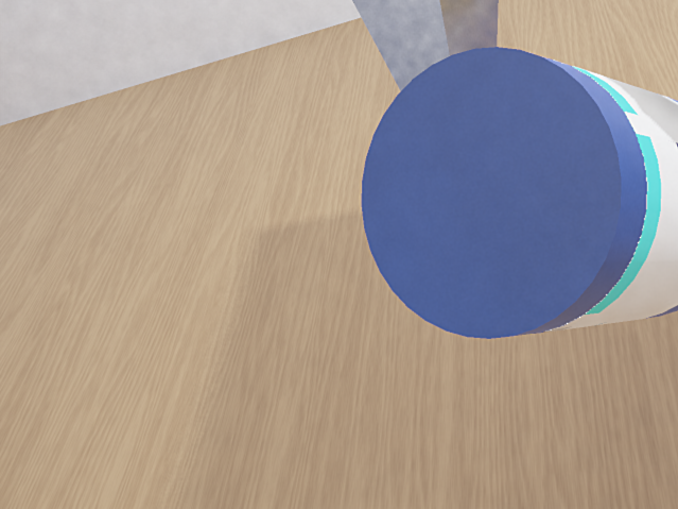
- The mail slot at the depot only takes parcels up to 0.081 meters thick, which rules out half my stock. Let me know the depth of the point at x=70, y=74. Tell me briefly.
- It's roughly 3.615 meters from the lens.
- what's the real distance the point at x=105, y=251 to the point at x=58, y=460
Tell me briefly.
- ~0.752 meters
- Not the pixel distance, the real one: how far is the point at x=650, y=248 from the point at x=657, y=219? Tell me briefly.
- About 0.007 meters apart.
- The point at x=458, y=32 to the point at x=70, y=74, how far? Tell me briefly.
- approx 3.441 meters
